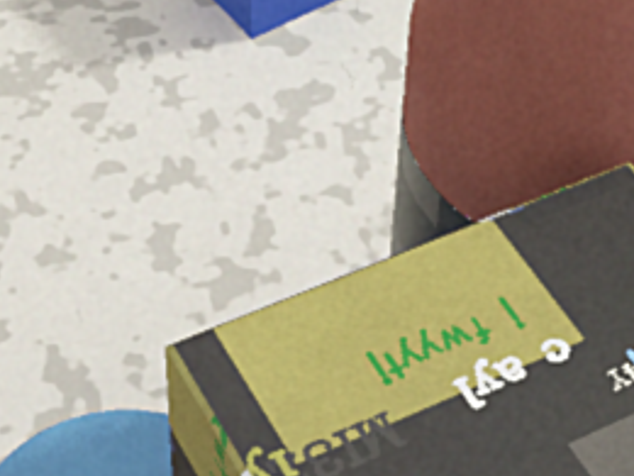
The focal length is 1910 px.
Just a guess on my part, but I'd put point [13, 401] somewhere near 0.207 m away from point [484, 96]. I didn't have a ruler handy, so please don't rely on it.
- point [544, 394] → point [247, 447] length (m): 0.038
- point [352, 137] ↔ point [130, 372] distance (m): 0.083
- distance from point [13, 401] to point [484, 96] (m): 0.158
